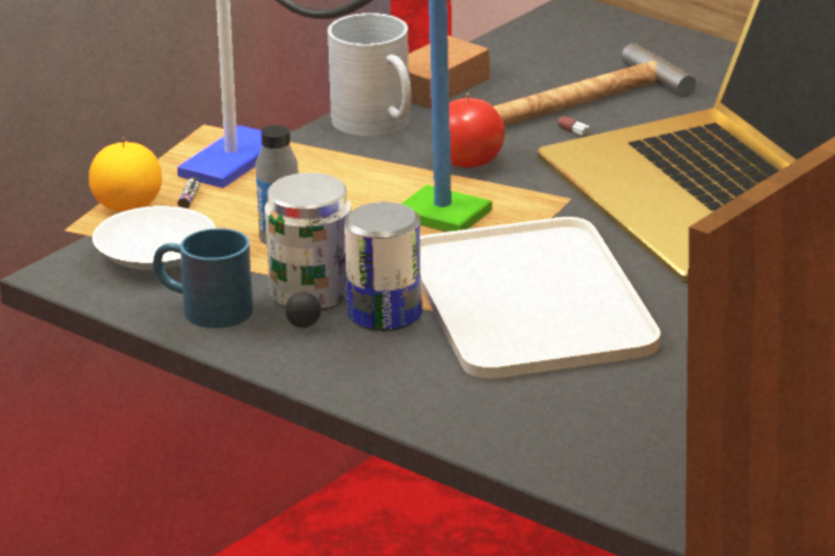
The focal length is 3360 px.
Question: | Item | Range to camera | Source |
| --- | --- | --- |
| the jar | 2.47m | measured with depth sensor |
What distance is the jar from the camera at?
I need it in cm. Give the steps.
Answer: Distance = 247.0 cm (as stated)
No estimate is needed, so the answer is 247.0 cm.
